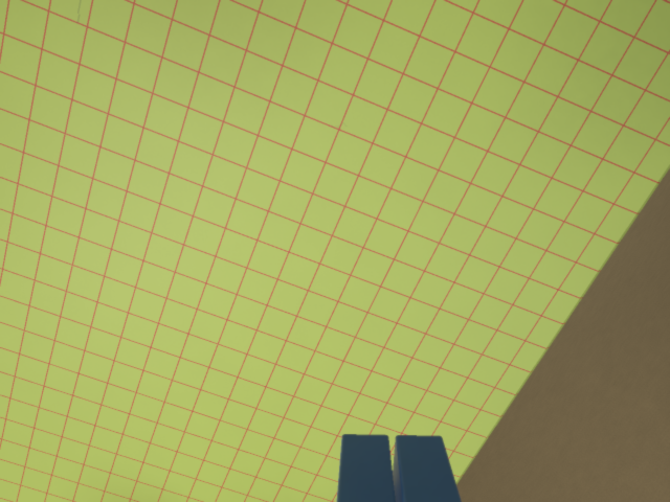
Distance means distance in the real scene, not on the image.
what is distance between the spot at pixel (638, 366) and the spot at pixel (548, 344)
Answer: 1.162 metres
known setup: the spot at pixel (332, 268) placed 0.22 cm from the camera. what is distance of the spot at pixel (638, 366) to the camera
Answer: 1.236 metres
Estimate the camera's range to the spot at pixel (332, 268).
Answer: Roughly 0.222 metres. The 0.22 cm figure must have the wrong number or unit.
